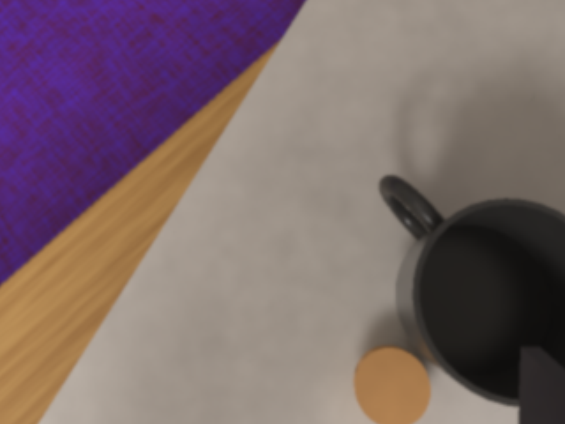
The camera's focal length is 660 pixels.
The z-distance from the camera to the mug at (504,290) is 393 millimetres.
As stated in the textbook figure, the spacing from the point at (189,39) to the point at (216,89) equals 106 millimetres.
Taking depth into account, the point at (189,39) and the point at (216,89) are 106 millimetres apart.
